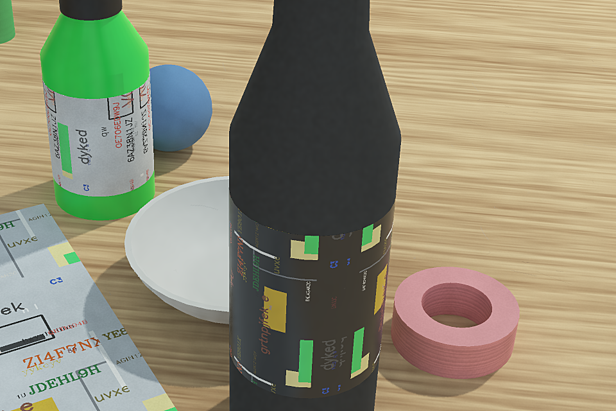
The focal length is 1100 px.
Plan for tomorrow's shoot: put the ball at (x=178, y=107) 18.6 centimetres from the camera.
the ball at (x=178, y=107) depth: 59.9 centimetres
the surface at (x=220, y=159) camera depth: 62.6 centimetres
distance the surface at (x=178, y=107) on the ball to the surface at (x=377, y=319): 23.3 centimetres
